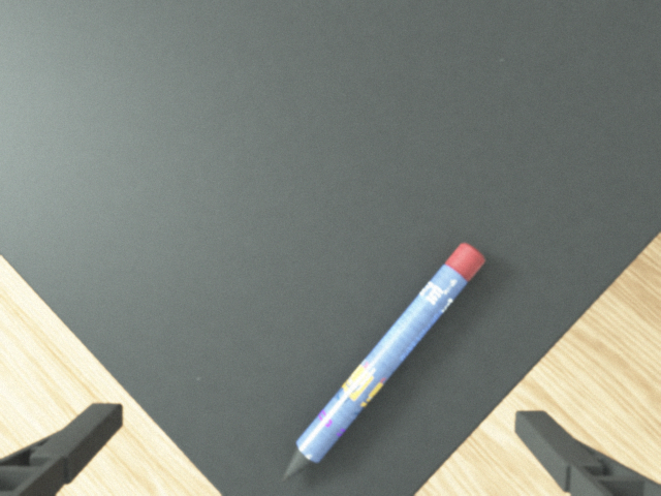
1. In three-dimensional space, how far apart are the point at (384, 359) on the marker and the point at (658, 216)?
Approximately 12.8 centimeters.
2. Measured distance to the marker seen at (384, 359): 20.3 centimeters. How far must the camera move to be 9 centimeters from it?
11.3 centimeters.
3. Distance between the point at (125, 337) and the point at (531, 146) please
Approximately 20.6 centimeters.
